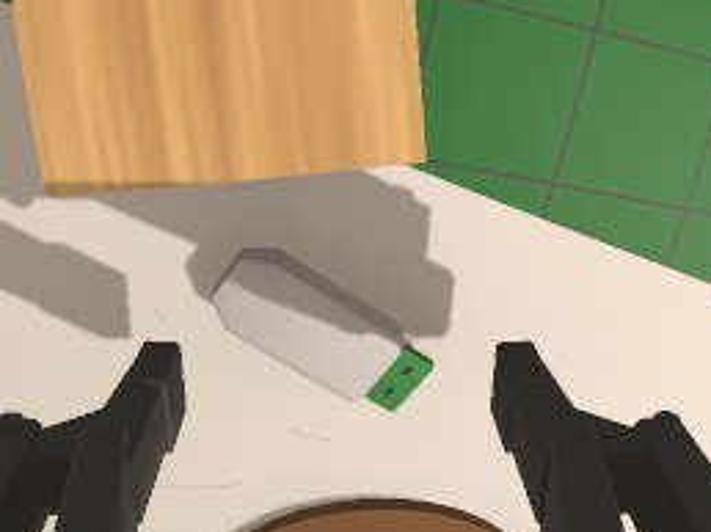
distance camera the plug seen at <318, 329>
5.8 in
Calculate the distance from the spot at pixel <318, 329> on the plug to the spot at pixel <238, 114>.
2.7 in
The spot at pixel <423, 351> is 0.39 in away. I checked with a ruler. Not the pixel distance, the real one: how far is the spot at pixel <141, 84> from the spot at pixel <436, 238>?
3.2 in
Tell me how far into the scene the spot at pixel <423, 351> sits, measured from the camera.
0.39 in can't be right. It looks like about 6.4 in.
